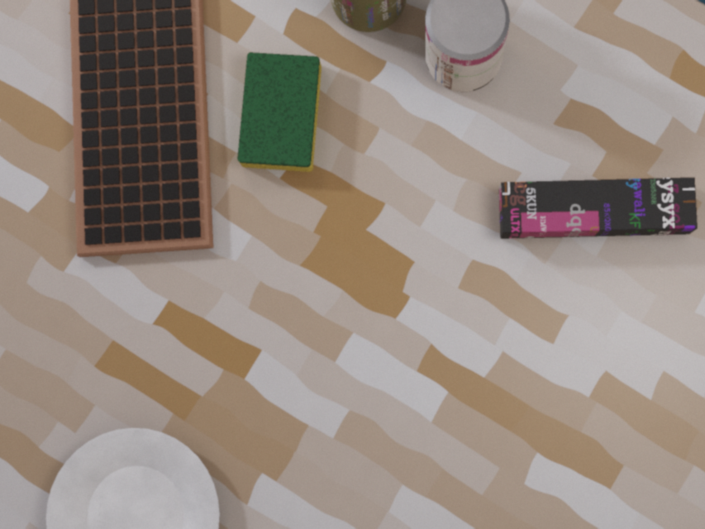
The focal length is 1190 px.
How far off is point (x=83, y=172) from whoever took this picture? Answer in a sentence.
Point (x=83, y=172) sits about 113.8 cm away.
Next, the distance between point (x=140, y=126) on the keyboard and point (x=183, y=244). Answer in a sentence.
My estimate is 12.2 cm.
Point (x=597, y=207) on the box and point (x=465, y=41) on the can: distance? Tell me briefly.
About 19.6 cm, straight-line.
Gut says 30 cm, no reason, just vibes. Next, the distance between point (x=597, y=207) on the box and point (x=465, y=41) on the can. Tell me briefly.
About 19.6 cm.
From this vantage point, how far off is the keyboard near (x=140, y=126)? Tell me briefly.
Maybe 114.1 cm.
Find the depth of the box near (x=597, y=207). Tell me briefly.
108.5 cm.
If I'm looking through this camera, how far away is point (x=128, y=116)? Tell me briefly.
Around 114.3 cm.
